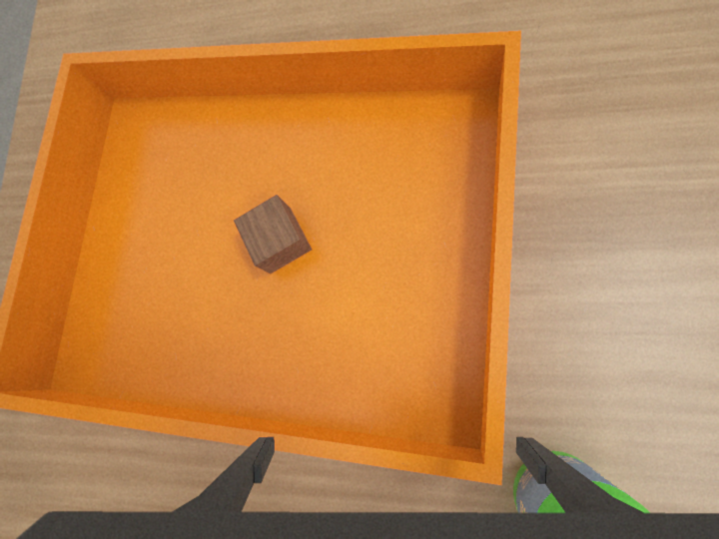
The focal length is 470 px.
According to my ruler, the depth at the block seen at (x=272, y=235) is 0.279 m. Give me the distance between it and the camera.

The camera sees the block seen at (x=272, y=235) at a depth of 0.279 m.

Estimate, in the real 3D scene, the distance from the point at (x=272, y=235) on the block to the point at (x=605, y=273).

From the point at (x=272, y=235) on the block to the point at (x=605, y=273) it is 0.191 m.

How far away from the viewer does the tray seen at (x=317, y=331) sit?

Relative to the camera, the tray seen at (x=317, y=331) sits at a depth of 0.289 m.

